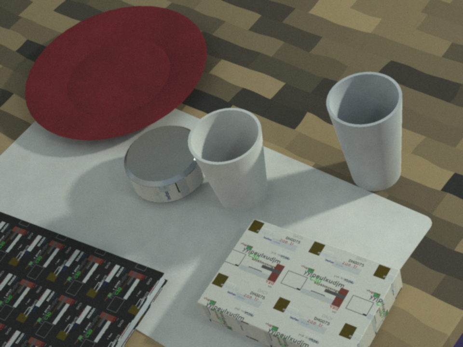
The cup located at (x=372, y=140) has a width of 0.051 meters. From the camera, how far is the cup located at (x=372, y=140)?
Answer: 0.746 meters
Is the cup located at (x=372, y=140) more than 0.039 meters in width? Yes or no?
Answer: yes
